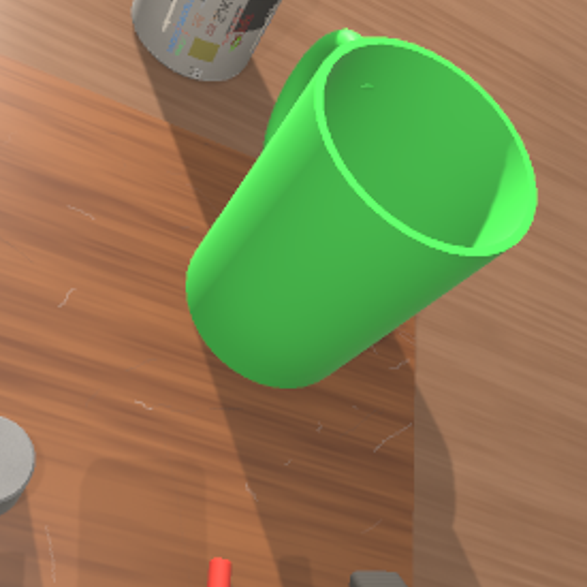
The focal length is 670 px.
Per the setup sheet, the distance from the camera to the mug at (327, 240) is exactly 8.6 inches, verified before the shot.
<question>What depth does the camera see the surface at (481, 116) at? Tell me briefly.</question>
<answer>10.3 inches from the camera.</answer>
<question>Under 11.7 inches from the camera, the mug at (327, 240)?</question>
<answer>yes</answer>
